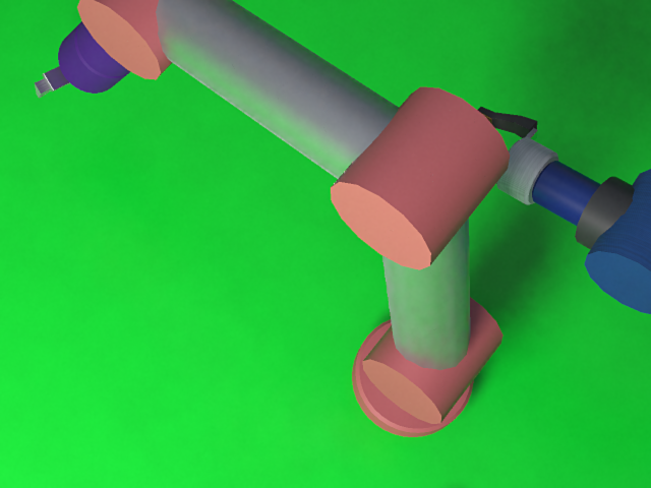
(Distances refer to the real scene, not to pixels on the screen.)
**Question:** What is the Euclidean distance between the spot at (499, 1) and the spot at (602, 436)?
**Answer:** Approx. 22.6 inches

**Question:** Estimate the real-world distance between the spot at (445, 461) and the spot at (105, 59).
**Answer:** Approx. 23.2 inches

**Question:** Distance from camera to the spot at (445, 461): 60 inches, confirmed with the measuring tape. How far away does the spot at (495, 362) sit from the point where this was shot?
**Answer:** Approx. 61.8 inches

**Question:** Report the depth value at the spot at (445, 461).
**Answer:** 60 inches

